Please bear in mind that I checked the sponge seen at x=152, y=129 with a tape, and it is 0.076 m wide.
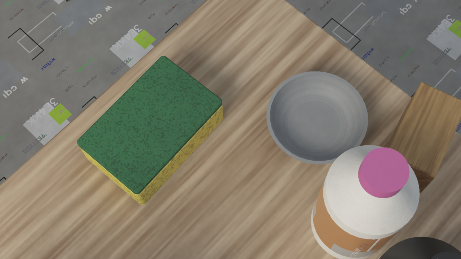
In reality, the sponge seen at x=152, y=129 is 0.076 m wide.
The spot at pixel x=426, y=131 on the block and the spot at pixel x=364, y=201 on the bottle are 0.113 m apart.
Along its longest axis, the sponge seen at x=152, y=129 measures 0.109 m.
